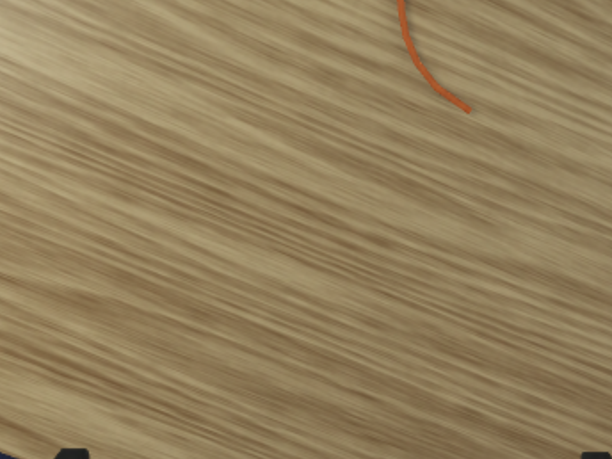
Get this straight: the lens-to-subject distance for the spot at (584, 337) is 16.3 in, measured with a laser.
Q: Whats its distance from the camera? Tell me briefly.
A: 16.3 in, as you mentioned.
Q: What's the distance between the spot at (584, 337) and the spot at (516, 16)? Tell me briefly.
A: 7.6 in
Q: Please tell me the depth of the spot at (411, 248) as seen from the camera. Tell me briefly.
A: That's 16.2 in.
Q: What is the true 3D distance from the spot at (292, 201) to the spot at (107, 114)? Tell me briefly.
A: I get 4.4 in.
